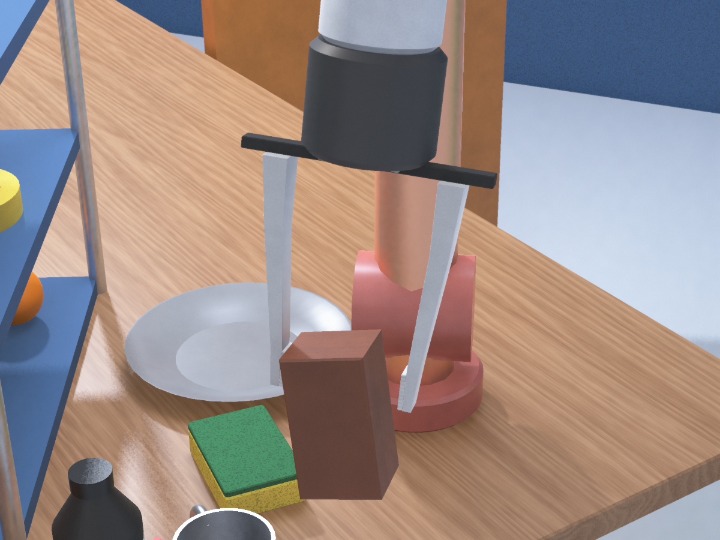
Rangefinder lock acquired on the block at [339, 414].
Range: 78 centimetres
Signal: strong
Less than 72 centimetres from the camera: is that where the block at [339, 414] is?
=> nope
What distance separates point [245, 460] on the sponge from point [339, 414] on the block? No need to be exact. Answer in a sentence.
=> I get 57 centimetres.
